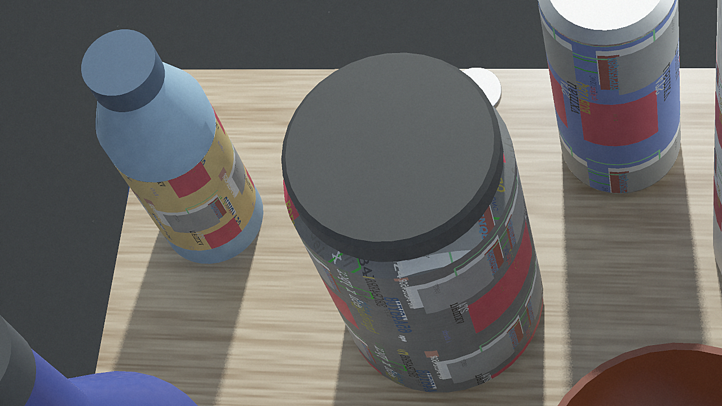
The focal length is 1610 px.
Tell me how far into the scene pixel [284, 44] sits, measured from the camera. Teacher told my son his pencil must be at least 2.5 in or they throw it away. approx. 67.3 in
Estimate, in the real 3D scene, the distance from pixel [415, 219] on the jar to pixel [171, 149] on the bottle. approx. 5.2 in
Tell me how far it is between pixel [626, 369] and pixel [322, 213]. approx. 6.2 in
